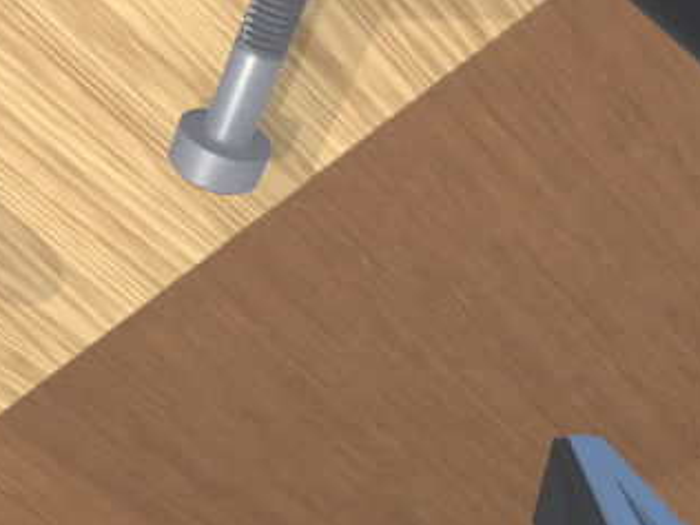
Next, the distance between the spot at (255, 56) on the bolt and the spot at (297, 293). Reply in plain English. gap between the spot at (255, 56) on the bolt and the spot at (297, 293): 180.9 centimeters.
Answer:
180.9 centimeters, going by the figure you gave.
